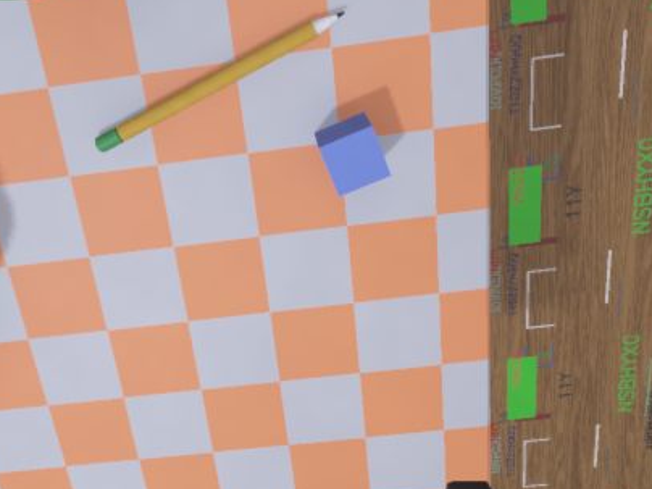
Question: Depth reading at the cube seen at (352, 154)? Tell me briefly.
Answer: 302mm, roughly.

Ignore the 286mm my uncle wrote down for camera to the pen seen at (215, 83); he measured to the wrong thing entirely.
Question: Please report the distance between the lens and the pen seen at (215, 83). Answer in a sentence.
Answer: It's about 300mm away.

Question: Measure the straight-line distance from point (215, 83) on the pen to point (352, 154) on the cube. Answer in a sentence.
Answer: I'd say 64mm.

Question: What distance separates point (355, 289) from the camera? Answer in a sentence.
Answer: I'd say 354mm.

